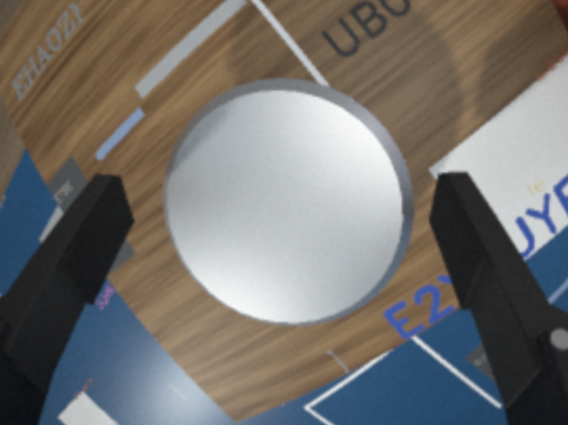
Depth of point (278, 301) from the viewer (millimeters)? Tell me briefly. Roughly 130 millimetres from the viewpoint.
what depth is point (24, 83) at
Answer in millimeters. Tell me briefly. It's roughly 173 millimetres from the lens.
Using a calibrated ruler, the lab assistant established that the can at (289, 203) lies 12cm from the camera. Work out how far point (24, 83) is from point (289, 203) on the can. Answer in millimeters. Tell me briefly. 166 millimetres
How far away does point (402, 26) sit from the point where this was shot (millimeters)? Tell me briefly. It's 129 millimetres away.
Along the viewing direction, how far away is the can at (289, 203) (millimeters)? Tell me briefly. Depth: 120 millimetres.
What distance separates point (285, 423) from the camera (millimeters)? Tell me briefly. That's 191 millimetres.
